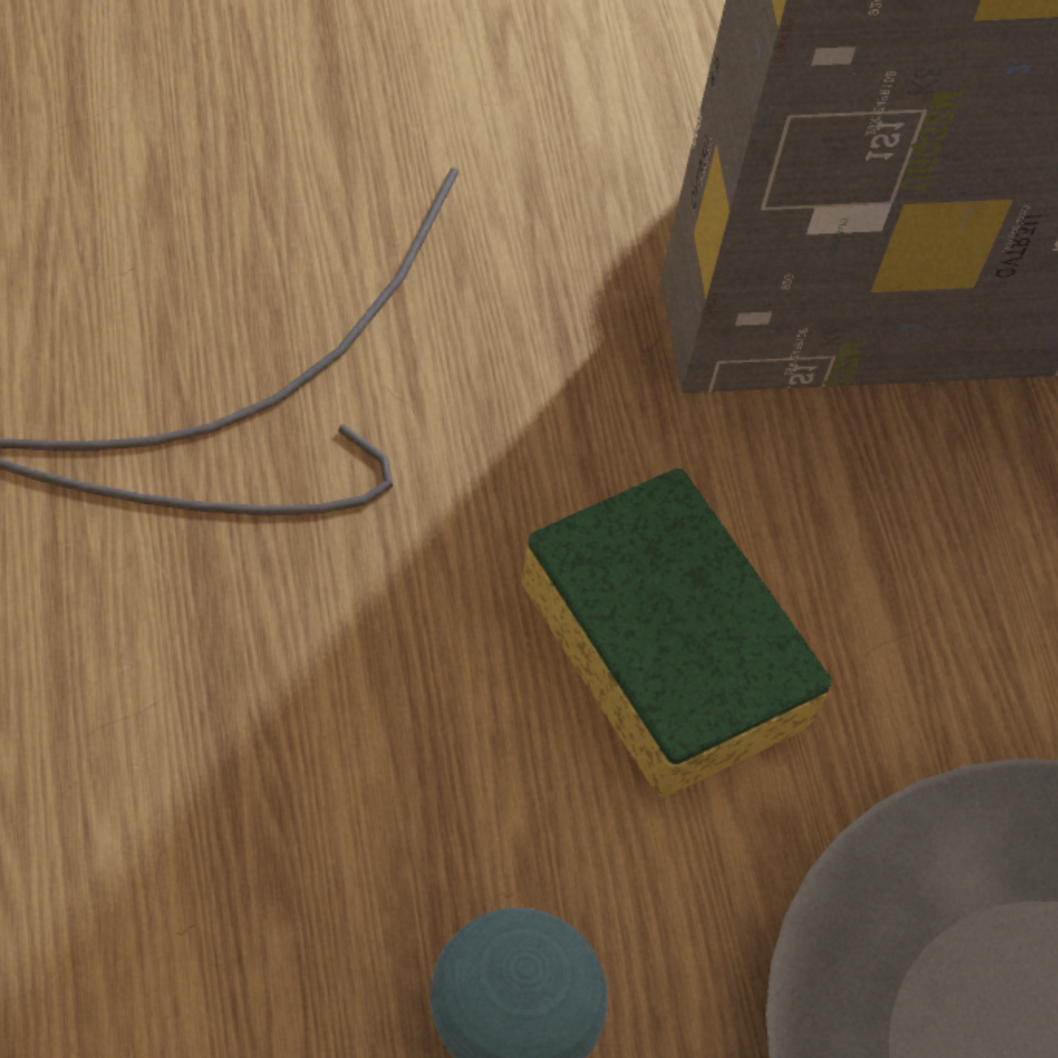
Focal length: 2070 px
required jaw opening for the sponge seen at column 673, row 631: 2.8 inches
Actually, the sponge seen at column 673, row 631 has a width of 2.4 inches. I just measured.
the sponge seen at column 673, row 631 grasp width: 2.4 inches
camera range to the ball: 21.4 inches
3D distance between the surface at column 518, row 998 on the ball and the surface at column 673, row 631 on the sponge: 5.2 inches
